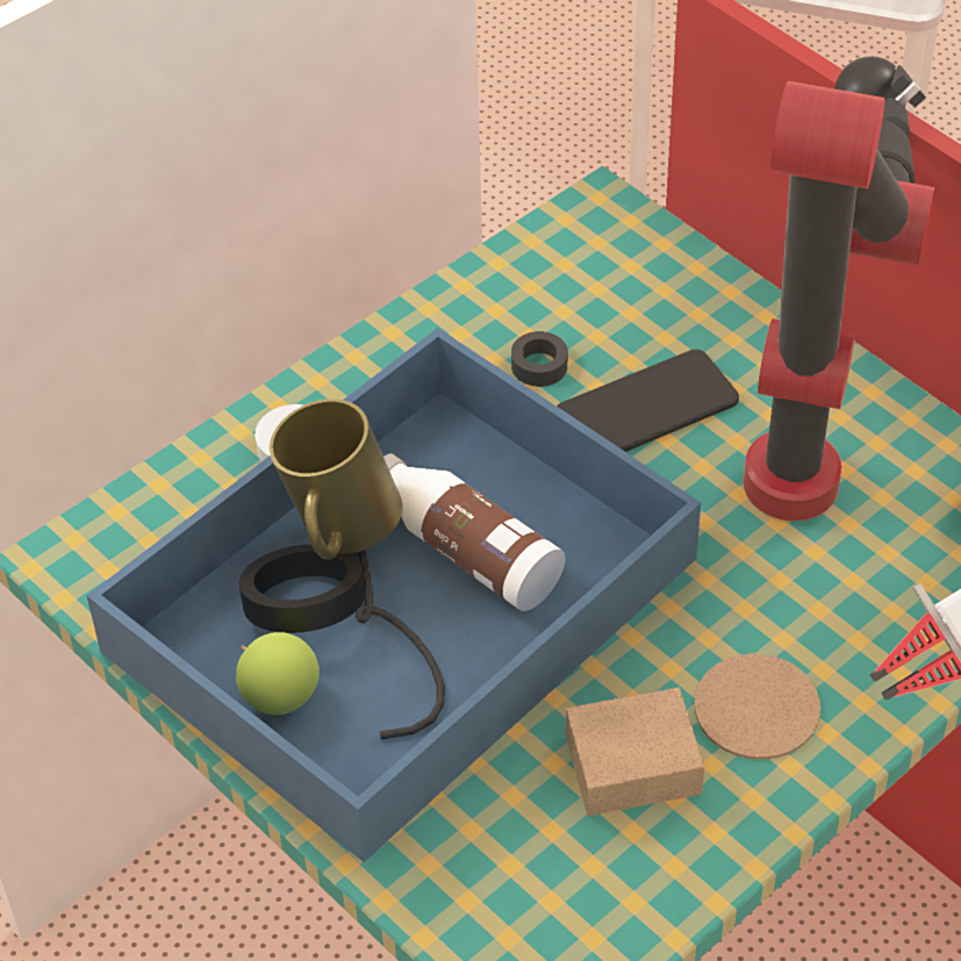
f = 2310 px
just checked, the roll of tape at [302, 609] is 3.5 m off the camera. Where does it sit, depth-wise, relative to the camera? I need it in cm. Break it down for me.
Distance from the camera = 350.0 cm (your figure)
There's nothing to calculate: the depth is 350.0 cm.
